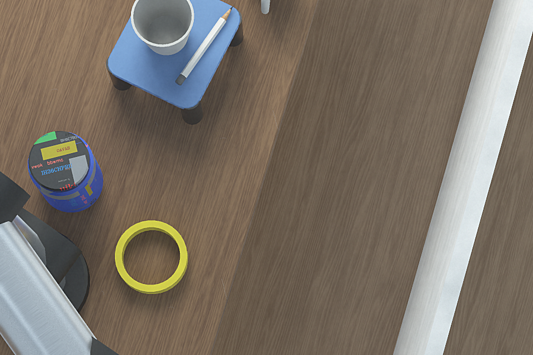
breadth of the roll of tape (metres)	0.09
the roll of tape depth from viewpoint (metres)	2.29
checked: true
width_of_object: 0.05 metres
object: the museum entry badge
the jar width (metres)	0.08
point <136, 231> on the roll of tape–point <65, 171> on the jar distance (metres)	0.16
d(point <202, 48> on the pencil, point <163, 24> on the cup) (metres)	0.06
